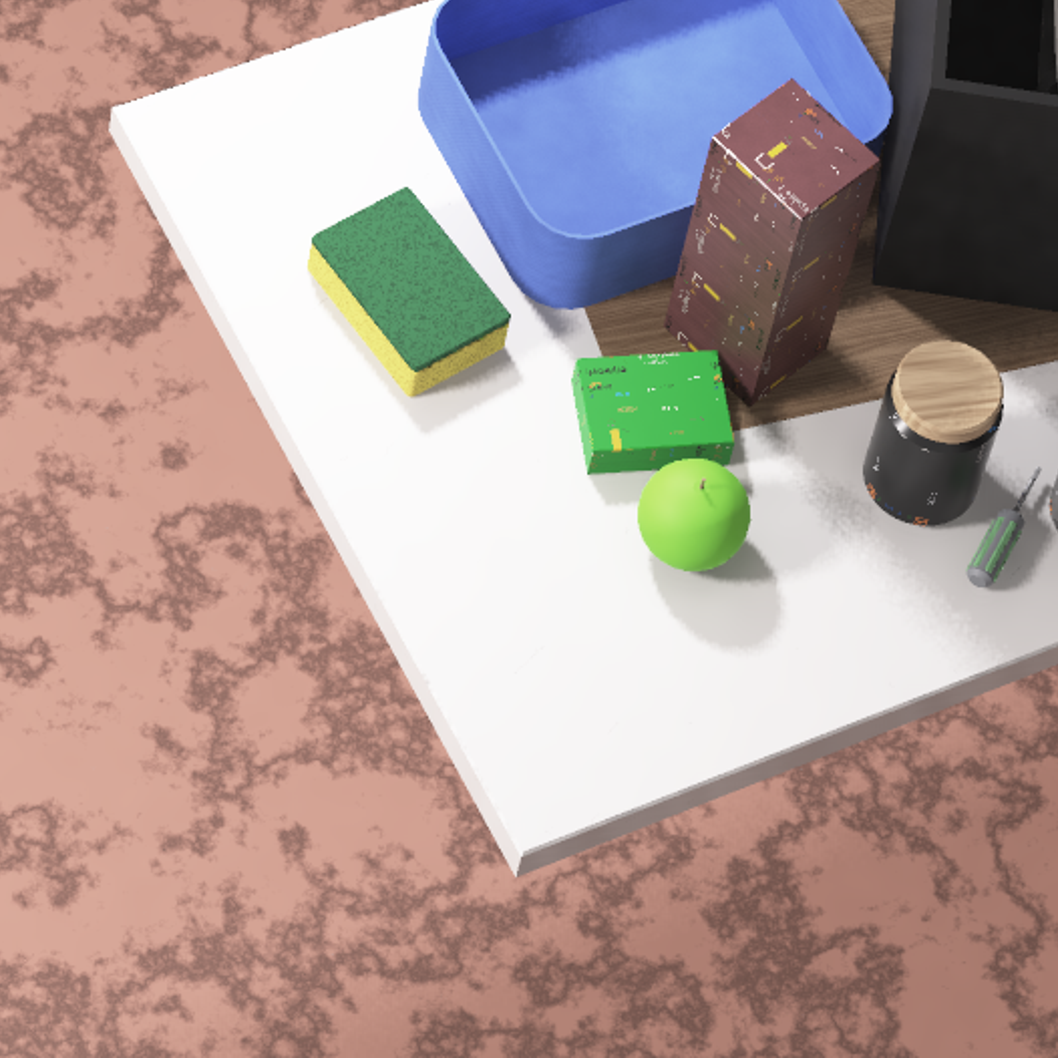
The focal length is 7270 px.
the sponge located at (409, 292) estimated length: 0.12 m
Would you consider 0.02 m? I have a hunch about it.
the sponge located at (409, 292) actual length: 0.12 m
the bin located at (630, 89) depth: 4.59 m
